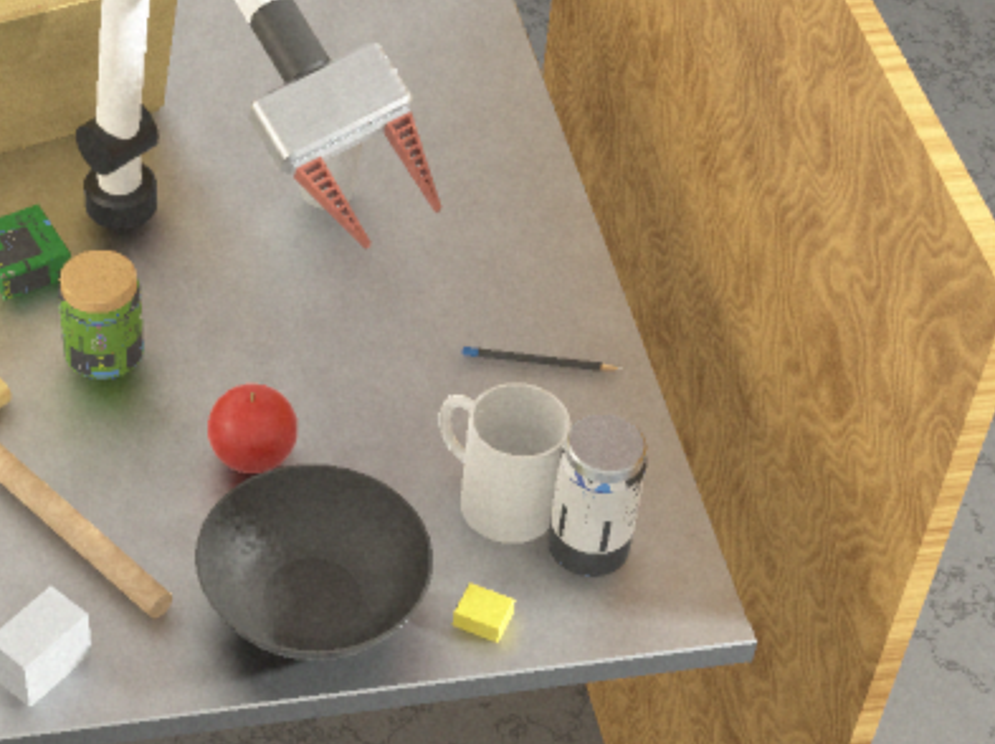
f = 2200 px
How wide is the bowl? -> Close to 0.19 meters.
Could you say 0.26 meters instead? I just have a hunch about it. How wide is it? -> Roughly 0.19 meters.
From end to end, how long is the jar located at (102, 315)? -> I'd put the jar located at (102, 315) at 0.11 meters.
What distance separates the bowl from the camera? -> The depth is 1.82 meters.
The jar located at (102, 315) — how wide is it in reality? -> 0.07 meters
